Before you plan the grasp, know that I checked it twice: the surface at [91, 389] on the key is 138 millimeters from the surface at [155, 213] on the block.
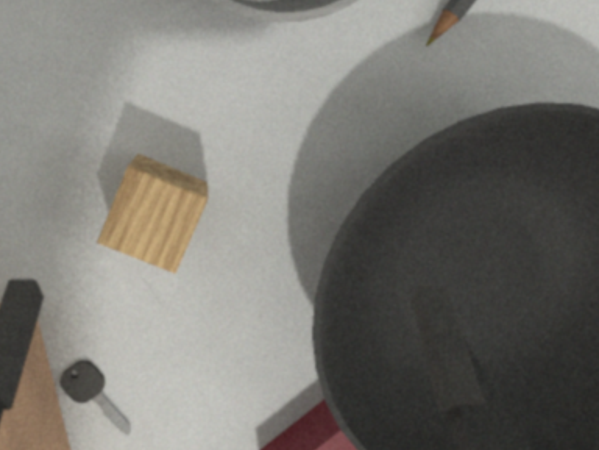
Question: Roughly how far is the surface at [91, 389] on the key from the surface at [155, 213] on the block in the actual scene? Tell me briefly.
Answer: The answer is 138 millimeters.

